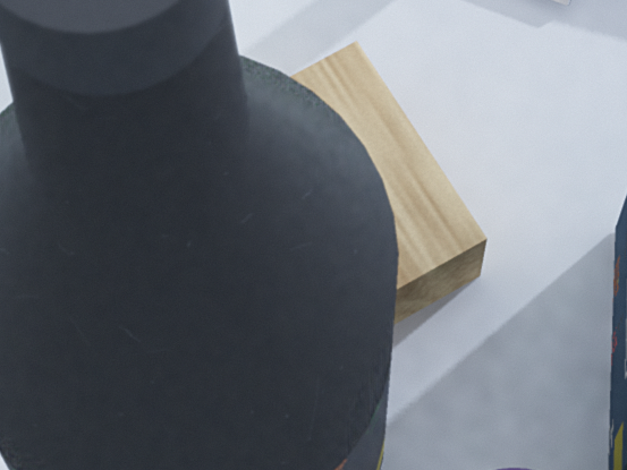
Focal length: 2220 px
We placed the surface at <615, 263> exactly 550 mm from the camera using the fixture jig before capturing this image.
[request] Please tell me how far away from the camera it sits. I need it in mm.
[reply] 550 mm.
